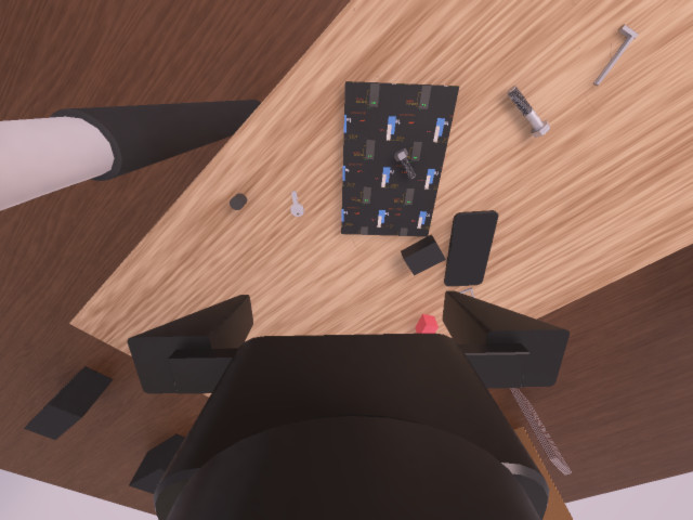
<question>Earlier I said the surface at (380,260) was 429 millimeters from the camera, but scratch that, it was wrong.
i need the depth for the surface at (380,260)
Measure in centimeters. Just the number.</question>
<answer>47.6</answer>
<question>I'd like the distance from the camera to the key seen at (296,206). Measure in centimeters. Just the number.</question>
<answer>42</answer>
